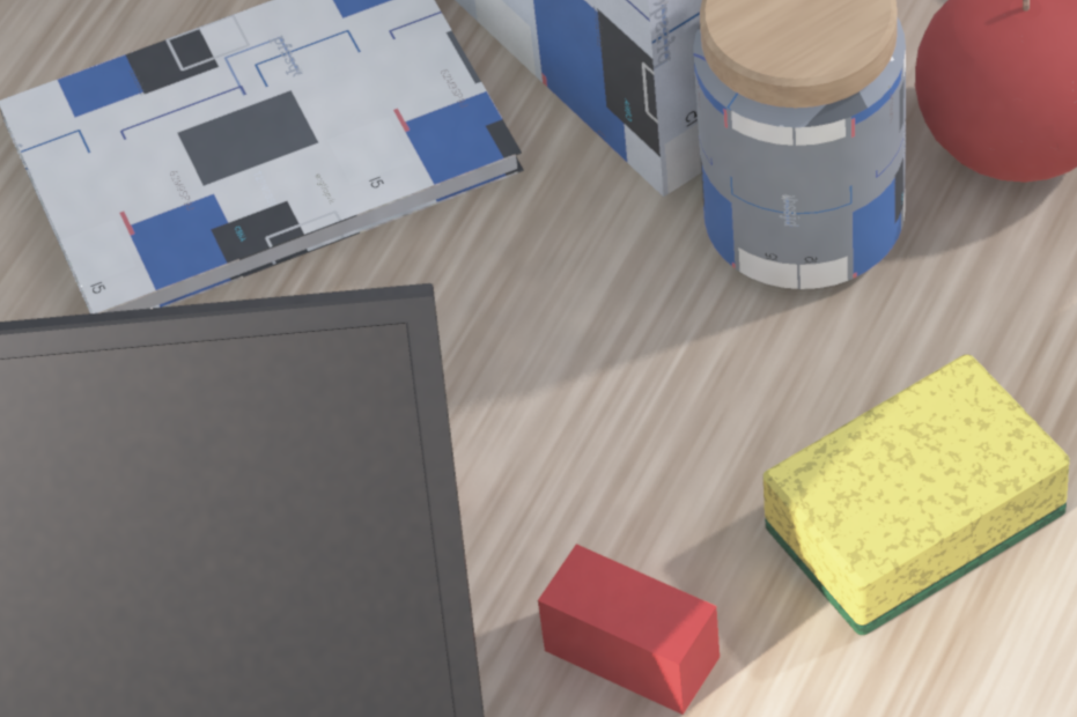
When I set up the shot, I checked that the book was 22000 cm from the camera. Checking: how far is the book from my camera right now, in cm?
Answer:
22000 cm can't be right. It looks like about 136.8 cm.
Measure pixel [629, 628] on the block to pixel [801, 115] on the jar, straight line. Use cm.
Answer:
18.8 cm
